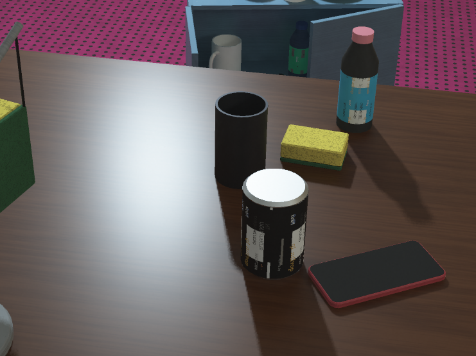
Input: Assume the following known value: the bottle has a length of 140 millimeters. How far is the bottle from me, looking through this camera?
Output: approx. 1167 millimeters
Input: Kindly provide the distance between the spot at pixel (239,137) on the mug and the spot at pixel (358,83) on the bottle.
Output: approx. 200 millimeters
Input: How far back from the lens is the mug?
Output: approx. 1053 millimeters
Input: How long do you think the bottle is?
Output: 140 millimeters
